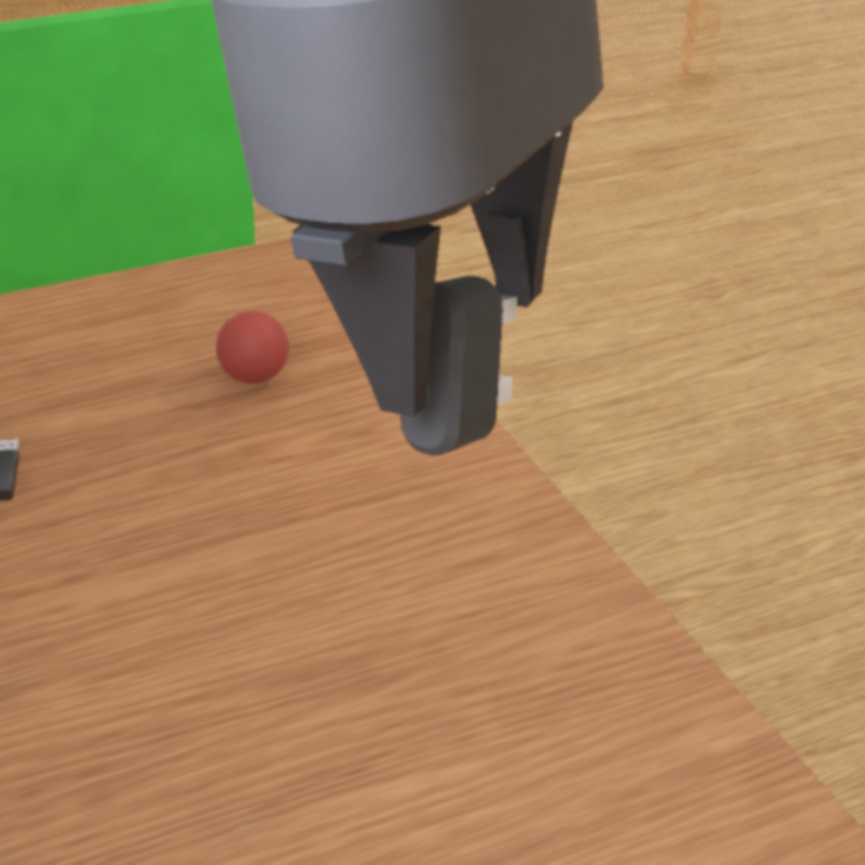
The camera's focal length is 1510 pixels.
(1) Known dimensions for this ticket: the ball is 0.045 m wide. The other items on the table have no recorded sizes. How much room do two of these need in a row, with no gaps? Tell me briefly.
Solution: That would be 0.09 m.
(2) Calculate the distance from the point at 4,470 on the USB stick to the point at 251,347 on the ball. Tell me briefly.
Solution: It comes to 0.168 m.
